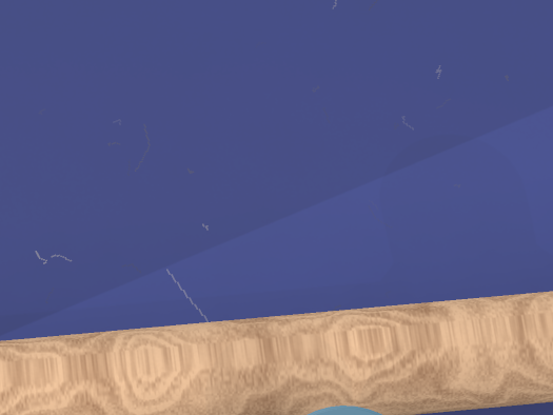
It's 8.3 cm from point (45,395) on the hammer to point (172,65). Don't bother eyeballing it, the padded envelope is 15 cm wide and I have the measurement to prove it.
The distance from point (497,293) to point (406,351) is 3.5 cm.
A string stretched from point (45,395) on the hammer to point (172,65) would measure 8.3 cm.
